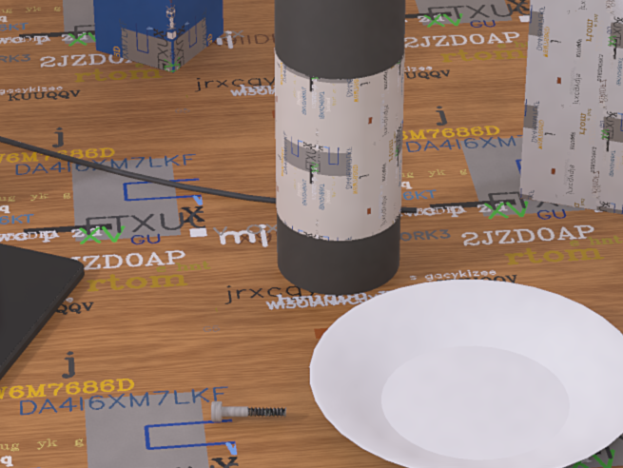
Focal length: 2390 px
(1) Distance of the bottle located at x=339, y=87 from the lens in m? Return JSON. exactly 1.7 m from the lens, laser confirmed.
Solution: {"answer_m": 1.7}
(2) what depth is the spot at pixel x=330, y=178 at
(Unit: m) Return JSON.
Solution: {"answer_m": 1.7}
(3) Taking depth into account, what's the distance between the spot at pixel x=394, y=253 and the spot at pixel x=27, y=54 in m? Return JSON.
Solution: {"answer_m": 0.5}
